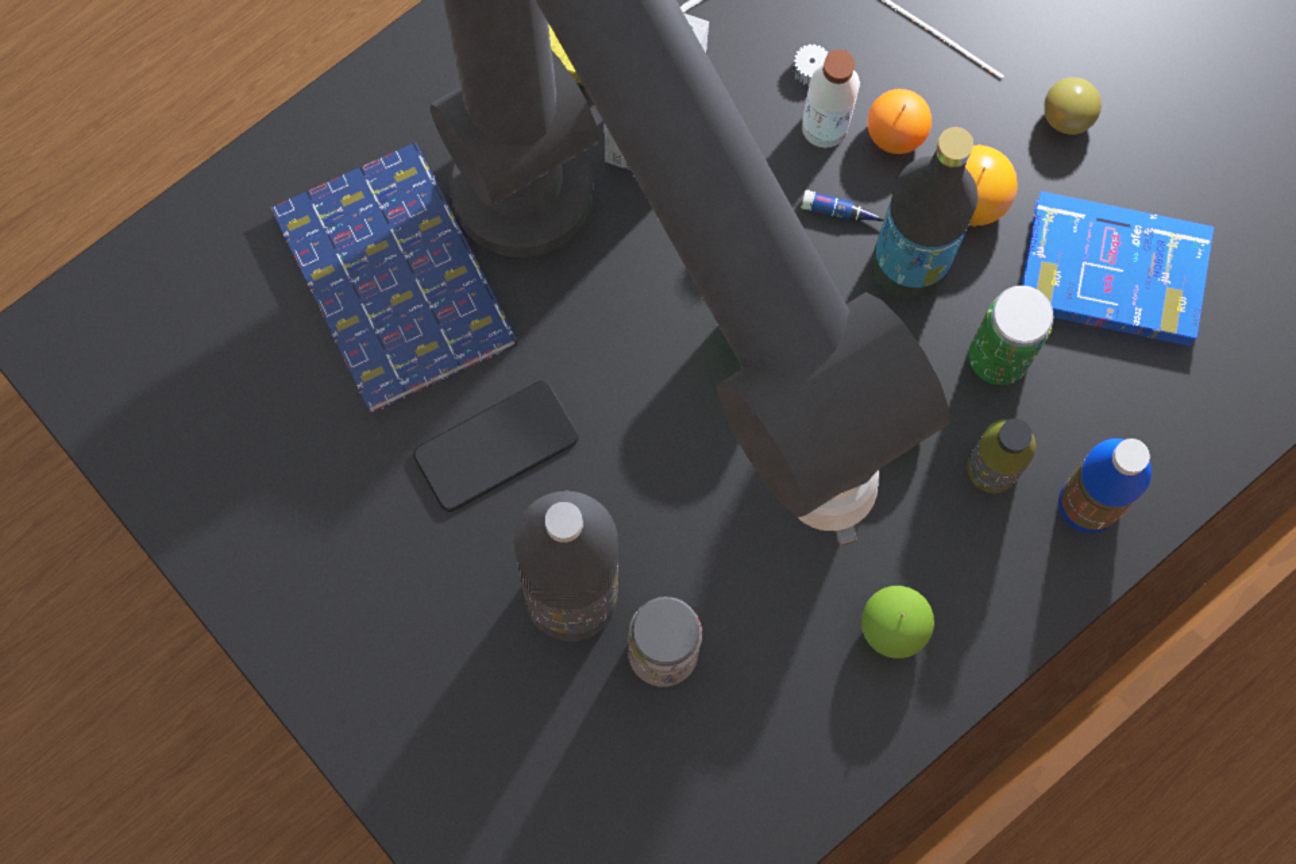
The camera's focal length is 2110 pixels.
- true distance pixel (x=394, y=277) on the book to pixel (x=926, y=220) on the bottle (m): 0.53
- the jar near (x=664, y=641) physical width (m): 0.06
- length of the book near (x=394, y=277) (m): 0.23
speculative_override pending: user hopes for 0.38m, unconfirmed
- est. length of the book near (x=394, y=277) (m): 0.23
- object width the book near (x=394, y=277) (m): 0.16
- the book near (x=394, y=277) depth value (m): 2.07
